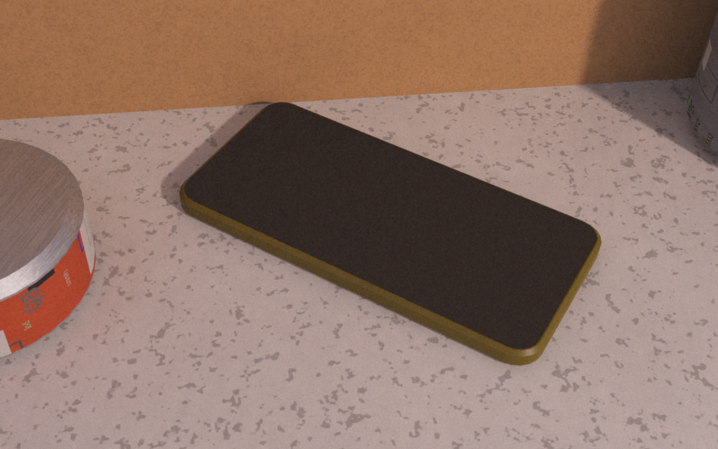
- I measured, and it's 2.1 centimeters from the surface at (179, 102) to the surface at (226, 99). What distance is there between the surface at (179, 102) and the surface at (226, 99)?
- 2.1 centimeters
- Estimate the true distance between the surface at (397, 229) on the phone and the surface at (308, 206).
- 3.7 centimeters
